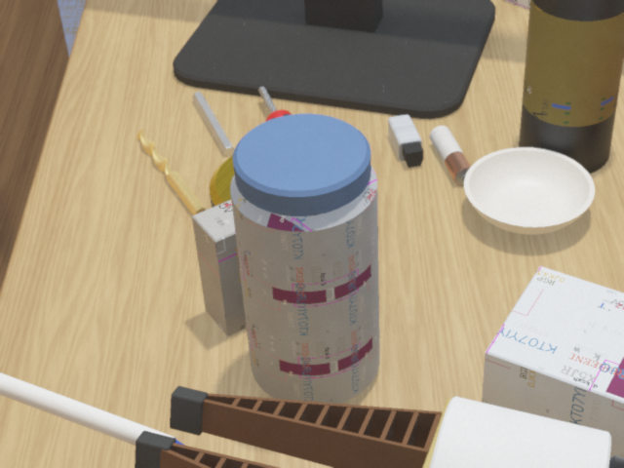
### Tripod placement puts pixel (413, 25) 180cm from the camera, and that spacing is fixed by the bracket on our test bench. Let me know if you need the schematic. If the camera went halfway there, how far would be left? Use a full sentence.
Going by the figure you gave, it's 90cm.

